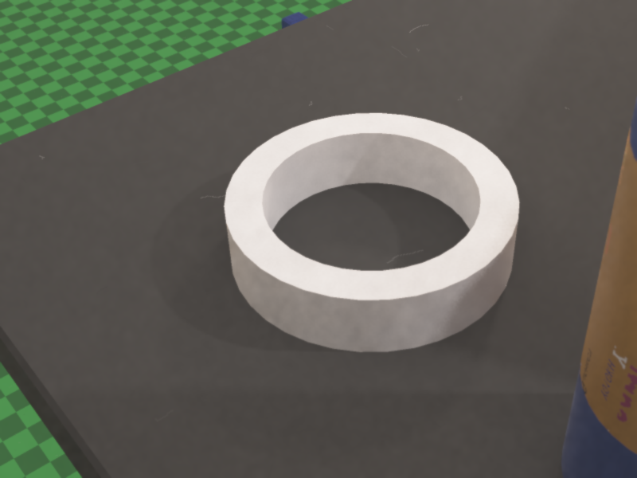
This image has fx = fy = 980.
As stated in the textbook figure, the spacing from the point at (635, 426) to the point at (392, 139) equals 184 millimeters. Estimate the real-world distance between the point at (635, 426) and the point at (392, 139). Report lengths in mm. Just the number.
184
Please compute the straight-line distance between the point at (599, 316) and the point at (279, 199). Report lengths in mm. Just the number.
174
